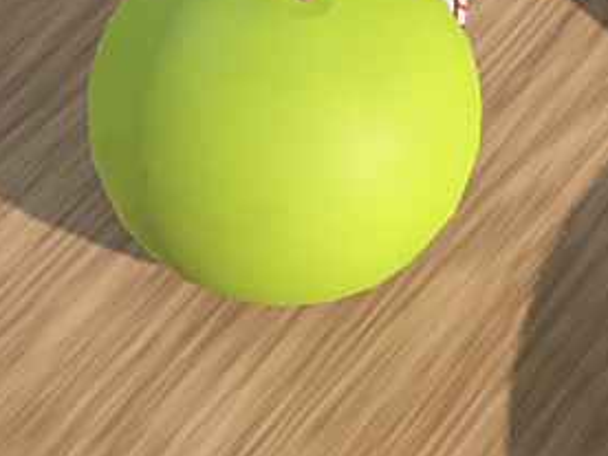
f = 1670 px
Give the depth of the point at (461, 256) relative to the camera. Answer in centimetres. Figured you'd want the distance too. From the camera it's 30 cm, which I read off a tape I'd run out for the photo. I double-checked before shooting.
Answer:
30 cm
